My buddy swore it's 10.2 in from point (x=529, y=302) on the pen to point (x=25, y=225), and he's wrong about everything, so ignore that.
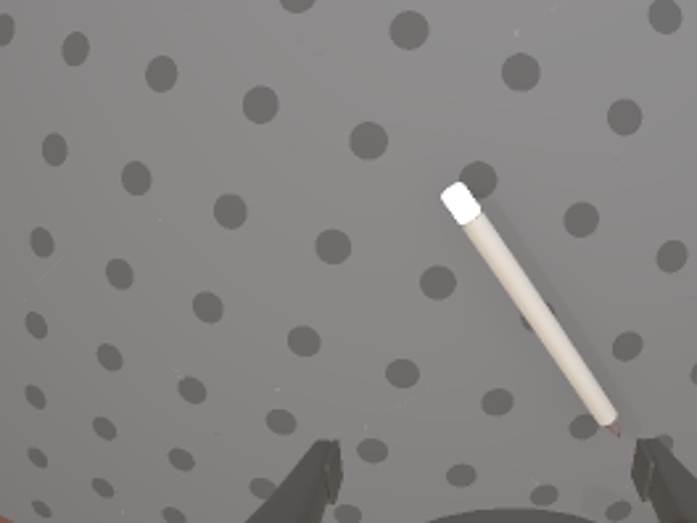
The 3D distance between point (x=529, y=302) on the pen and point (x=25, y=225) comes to 8.8 in.
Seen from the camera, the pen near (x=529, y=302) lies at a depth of 8.4 in.
